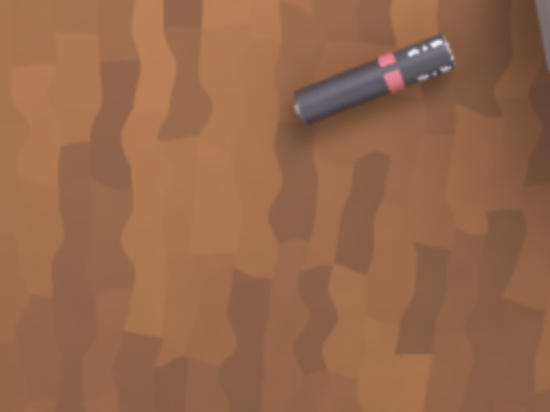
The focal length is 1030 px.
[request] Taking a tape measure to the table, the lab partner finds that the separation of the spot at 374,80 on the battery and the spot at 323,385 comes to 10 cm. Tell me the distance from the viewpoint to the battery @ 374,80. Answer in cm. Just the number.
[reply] 28
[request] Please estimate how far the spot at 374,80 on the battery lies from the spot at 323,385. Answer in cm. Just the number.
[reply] 10
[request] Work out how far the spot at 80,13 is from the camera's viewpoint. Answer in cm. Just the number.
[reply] 28.7
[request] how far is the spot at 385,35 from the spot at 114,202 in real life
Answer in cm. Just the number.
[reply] 9.3
